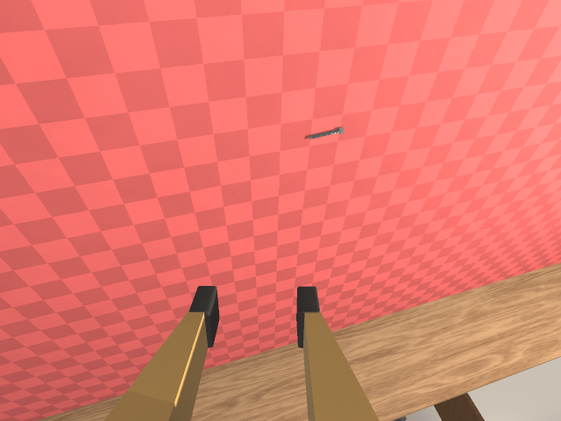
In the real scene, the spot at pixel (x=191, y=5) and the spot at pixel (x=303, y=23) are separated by 8.1 cm, point to point.
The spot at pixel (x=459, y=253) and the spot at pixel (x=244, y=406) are 49.6 cm apart.
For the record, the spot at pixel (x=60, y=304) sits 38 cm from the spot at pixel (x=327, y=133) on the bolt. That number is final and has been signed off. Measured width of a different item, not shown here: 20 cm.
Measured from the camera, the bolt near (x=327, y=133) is 34.3 cm away.
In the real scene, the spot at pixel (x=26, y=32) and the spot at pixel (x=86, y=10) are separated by 4 cm, point to point.
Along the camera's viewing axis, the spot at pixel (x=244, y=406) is 66.3 cm out.
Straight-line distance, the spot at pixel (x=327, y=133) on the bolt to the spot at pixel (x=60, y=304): 38 cm.
